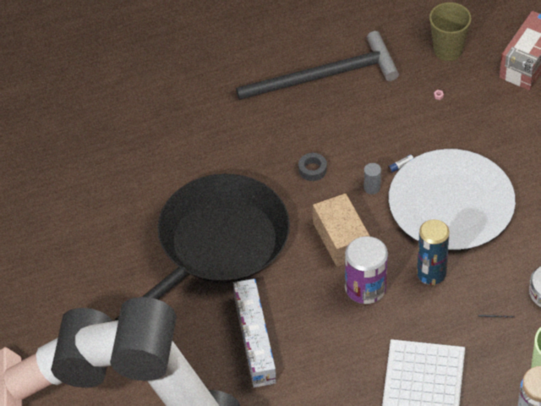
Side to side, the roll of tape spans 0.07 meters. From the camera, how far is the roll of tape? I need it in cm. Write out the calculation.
Real span ≈ 7.0 cm (as stated)
Edge pixels: (298, 167), (326, 167)
Span in pixels = 326 − 298 = 28 px
Focal length ≈ 2070 px
Depth = focal length × real span ÷ span in pixels = 2070 × 7.0 ÷ 28 = 517.5 cm
